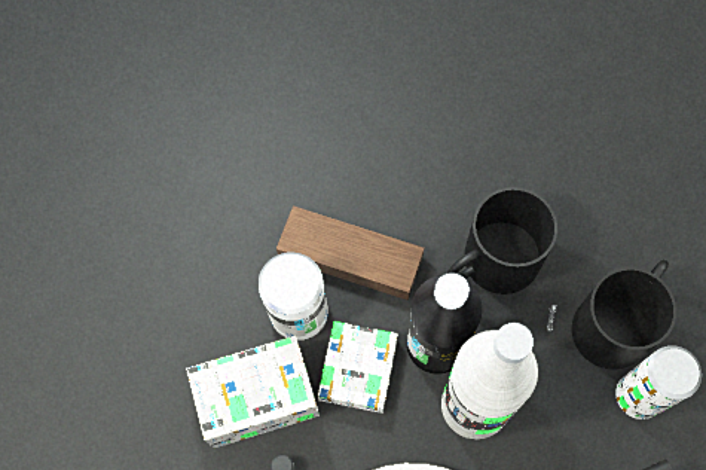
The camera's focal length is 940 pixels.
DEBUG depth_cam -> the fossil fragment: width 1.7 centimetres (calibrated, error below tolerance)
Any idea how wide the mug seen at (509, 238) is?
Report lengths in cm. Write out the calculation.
Distance from the camera ≈ 107.6 cm
Edge pixels: (471, 224), (544, 258)
Span in the image = √((544 - 471)² + (258 - 224)²) = 81 px
Actual span = distance from the camera · span in the image / focal length = 107.6 · 81 / 940 = 9.3 cm
